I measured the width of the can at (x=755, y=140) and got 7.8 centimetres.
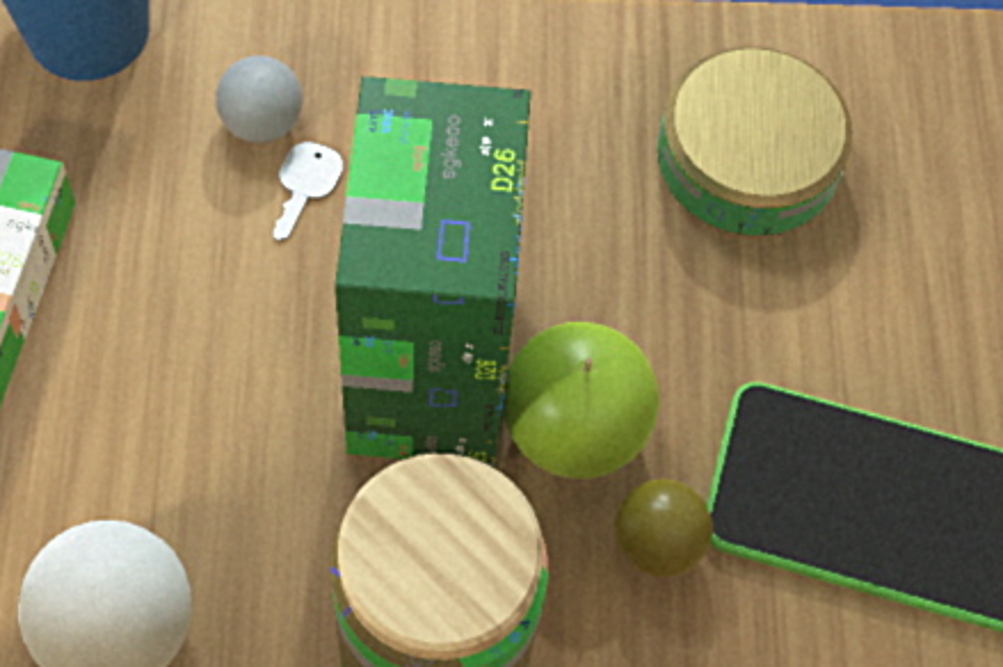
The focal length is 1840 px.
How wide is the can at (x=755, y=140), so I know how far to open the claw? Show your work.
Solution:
Real size ≈ 7.8 cm, as given
No estimate is needed, so the answer is 7.8 cm.
